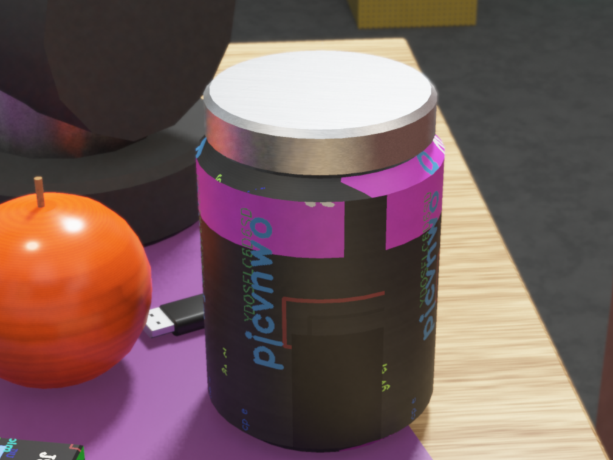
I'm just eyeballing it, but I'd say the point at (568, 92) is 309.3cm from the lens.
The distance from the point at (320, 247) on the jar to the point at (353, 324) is 2.9cm.
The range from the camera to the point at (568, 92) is 300.6cm.
